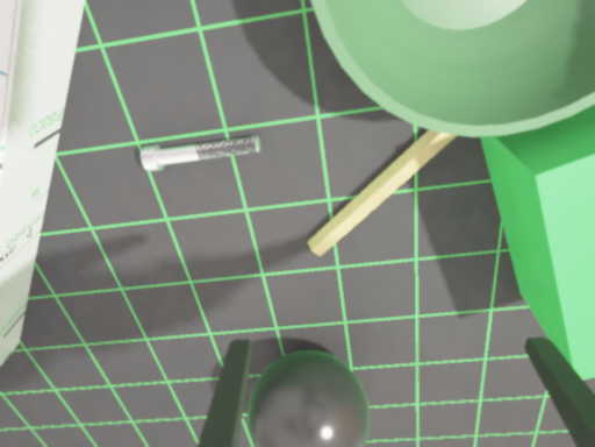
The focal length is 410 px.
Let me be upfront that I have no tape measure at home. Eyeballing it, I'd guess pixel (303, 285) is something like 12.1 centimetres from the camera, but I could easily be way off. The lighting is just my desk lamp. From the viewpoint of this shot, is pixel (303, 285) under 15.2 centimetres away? no
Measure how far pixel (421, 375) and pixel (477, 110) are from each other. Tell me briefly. Around 15.3 centimetres, point to point.
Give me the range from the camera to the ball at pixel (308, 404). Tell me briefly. Around 16.8 centimetres.
